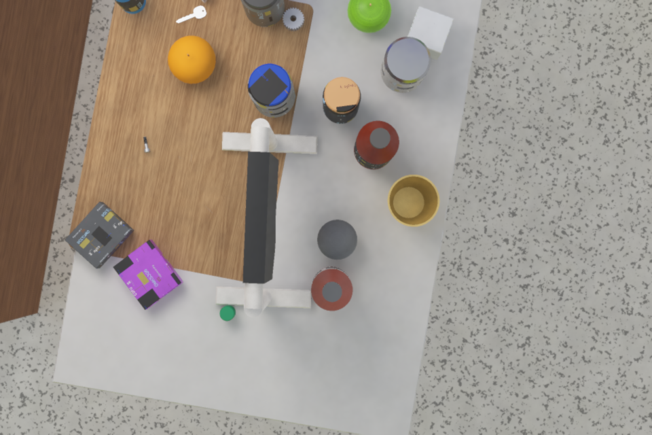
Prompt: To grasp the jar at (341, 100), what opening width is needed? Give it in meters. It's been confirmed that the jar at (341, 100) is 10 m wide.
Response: 10 m can't be right. It looks like about 0.06 m.

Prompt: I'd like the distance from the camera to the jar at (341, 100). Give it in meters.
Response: Around 1.47 m

